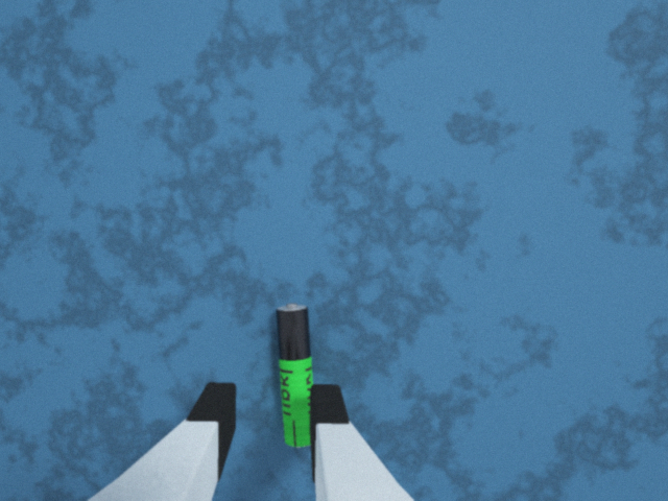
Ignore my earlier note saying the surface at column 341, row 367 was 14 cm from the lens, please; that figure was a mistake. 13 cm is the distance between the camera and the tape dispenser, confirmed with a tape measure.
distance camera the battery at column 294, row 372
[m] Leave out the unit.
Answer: 0.168
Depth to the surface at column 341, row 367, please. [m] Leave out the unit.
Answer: 0.178
